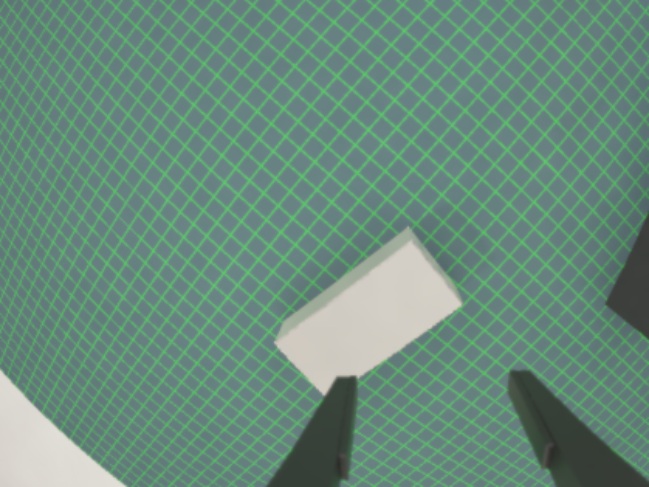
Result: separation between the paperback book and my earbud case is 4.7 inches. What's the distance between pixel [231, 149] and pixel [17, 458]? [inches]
63 inches.
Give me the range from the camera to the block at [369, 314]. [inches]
7.9 inches.
